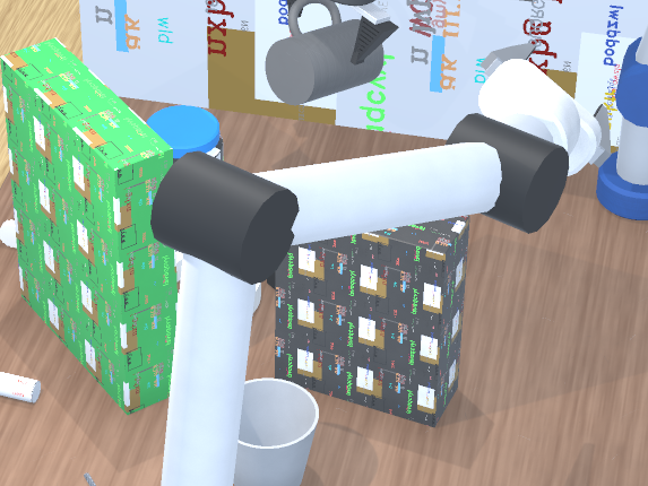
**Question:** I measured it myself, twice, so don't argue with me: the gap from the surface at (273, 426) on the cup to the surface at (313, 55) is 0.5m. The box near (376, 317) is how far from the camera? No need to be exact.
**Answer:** That's 2.3m.

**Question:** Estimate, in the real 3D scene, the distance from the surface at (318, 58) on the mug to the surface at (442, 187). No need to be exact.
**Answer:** I get 0.8m.

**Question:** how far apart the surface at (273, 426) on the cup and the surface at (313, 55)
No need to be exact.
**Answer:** Based on your figure, 0.5m.

